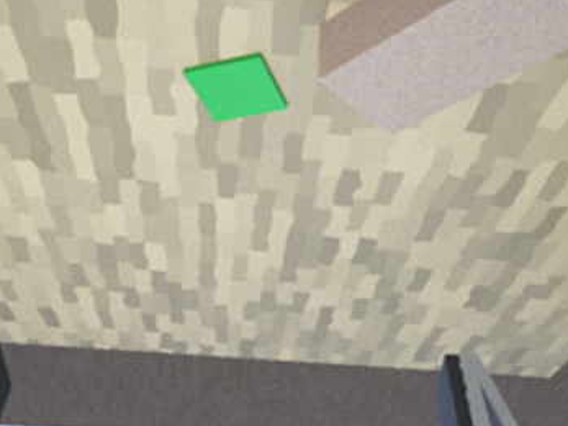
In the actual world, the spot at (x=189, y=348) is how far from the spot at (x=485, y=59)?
approx. 59.3 cm
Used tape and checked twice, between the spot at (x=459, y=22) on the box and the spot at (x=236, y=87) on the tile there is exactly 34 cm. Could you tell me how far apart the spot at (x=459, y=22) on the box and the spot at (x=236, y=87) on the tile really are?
34 cm
